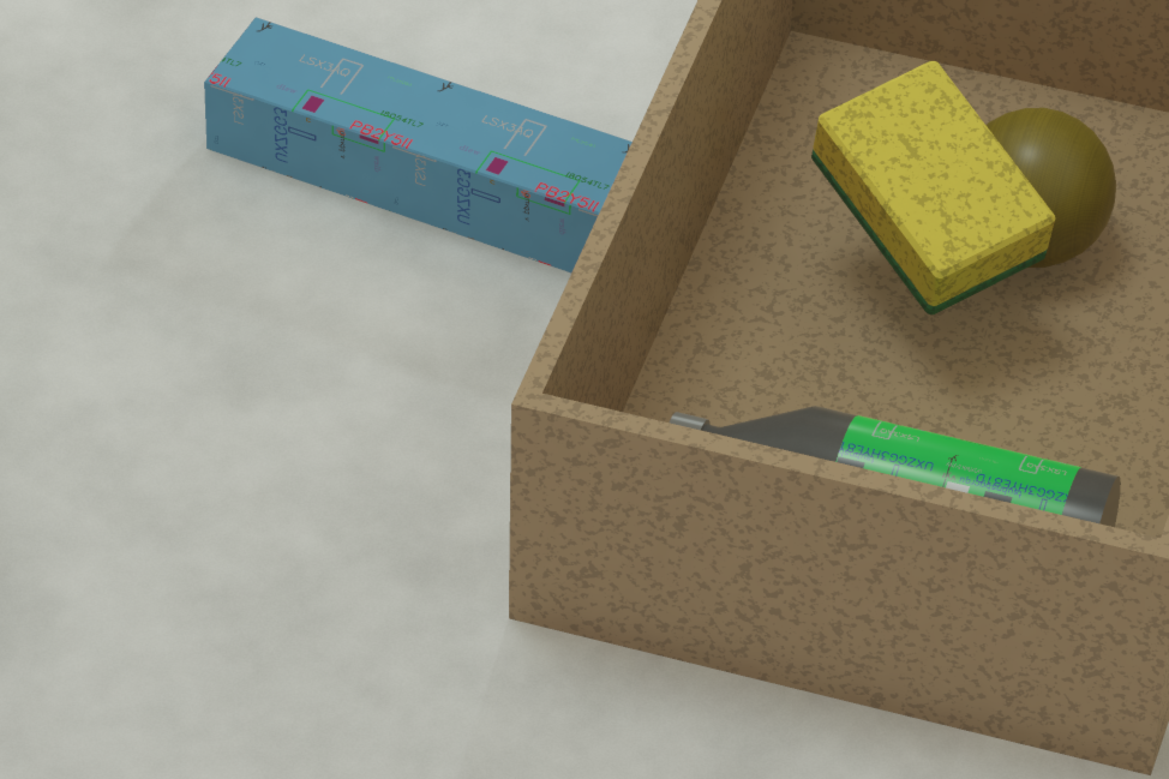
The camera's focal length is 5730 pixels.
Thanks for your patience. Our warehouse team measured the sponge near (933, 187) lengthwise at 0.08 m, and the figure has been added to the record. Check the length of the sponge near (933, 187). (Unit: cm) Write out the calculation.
Real span = 8.0 cm (your figure)
No estimate is needed, so the answer is 8.0 cm.
